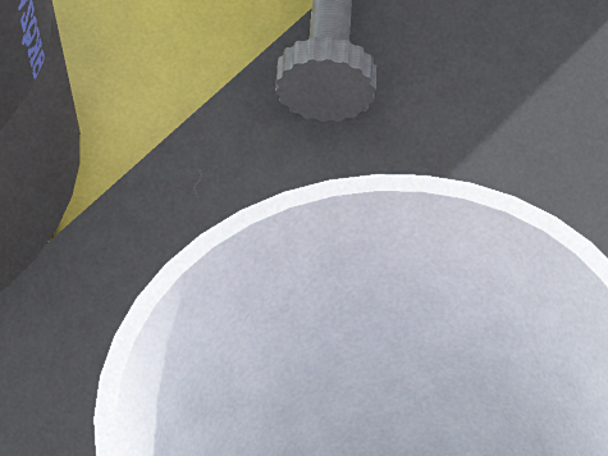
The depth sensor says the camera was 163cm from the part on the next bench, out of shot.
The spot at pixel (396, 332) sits 48cm from the camera.
